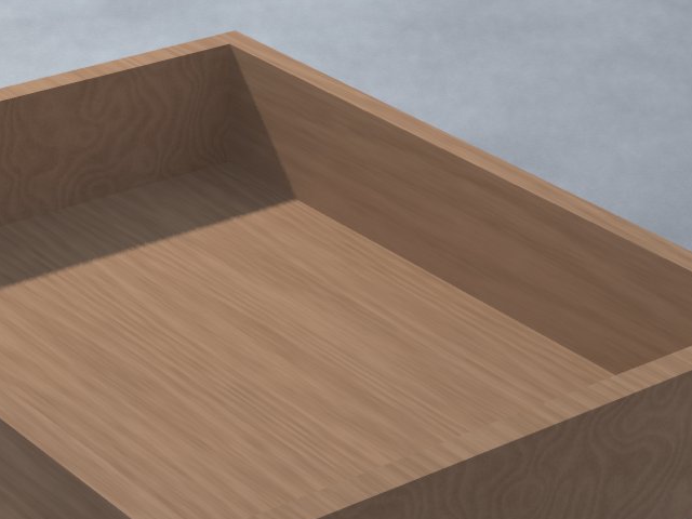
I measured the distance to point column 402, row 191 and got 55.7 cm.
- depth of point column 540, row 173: 61.9 cm
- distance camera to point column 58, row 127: 57.3 cm
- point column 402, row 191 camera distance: 55.7 cm
